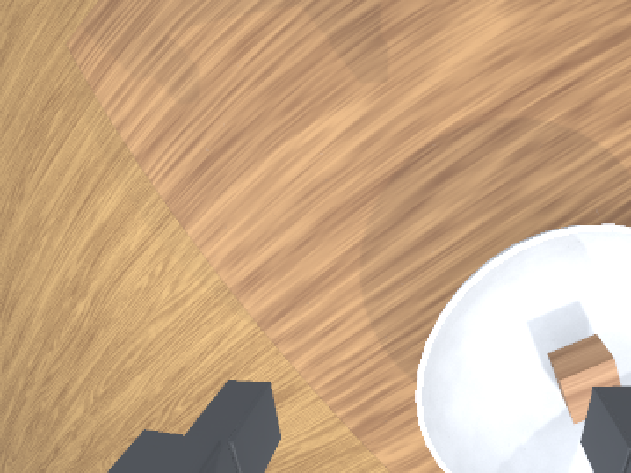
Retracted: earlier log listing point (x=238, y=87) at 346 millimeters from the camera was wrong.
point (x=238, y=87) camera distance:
273 millimeters
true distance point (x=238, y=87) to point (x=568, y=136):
209 millimeters
